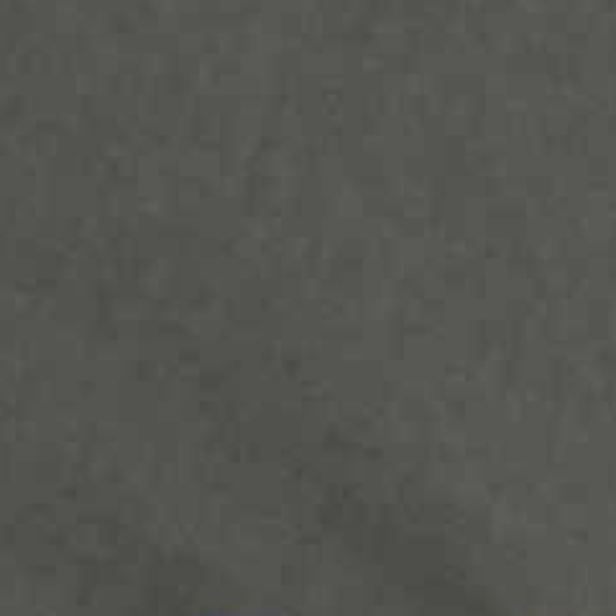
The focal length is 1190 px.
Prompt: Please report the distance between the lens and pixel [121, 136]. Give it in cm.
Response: 16.4 cm

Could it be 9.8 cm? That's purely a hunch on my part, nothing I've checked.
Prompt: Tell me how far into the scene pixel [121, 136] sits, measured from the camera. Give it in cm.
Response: 16.4 cm

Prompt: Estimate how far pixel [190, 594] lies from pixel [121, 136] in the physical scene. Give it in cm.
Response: 6.2 cm

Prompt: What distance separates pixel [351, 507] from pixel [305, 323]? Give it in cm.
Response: 2.6 cm

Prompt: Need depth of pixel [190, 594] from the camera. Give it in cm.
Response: 15.9 cm

